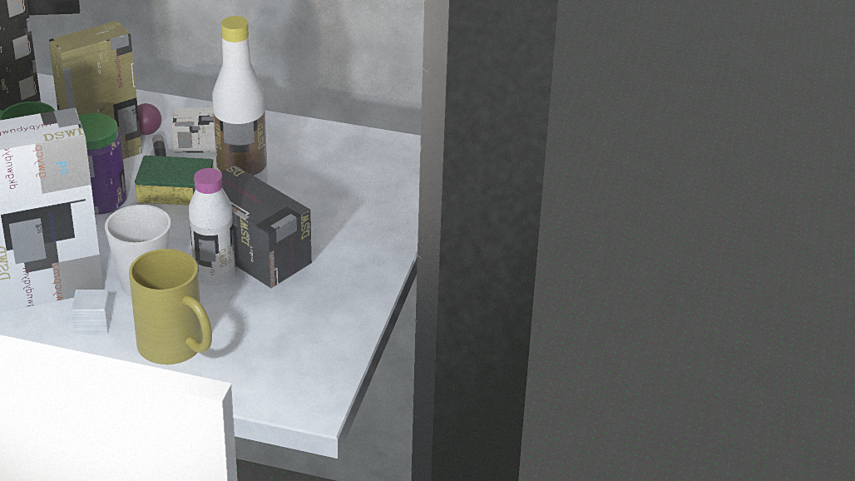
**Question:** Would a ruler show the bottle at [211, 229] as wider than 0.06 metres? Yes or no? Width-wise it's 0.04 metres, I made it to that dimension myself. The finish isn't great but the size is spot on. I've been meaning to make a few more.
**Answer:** No

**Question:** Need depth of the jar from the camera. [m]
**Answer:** 1.65

